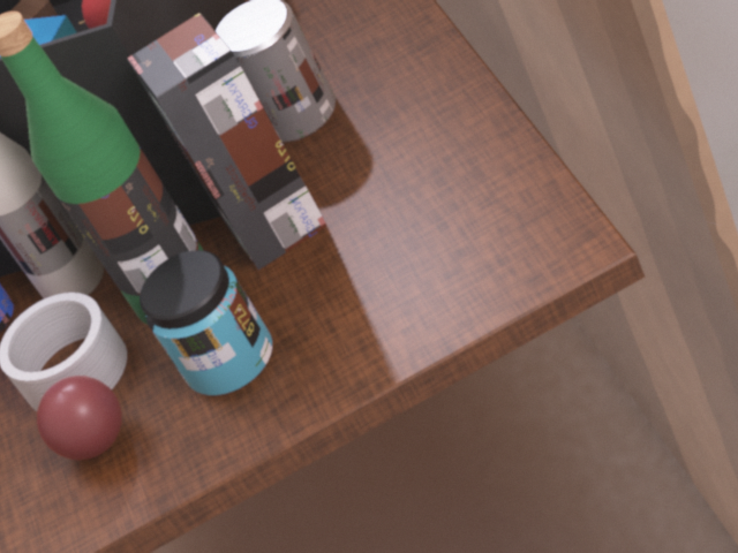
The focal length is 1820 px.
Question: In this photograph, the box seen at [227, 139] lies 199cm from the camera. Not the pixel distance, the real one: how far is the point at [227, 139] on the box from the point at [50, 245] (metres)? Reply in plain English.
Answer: Going straight from the point at [227, 139] on the box to the point at [50, 245] covers 0.28 m.

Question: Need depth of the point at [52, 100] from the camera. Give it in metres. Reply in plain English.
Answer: The depth of the point at [52, 100] is 1.9 m.

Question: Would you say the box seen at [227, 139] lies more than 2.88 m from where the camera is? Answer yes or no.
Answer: No

